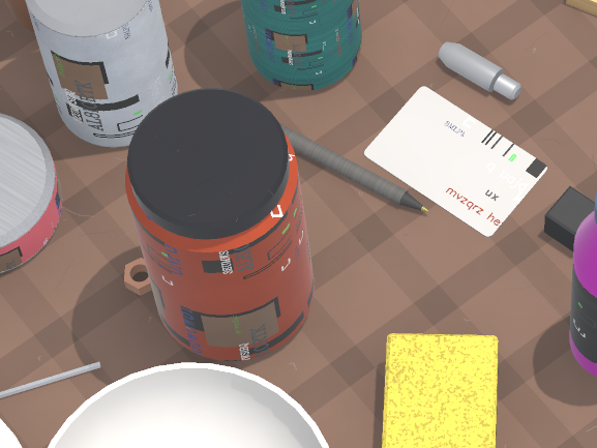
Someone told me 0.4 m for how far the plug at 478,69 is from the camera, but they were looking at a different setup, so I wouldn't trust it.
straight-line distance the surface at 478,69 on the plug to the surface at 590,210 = 0.1 m
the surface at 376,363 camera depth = 1.4 m
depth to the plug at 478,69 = 1.5 m
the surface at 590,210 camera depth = 1.4 m
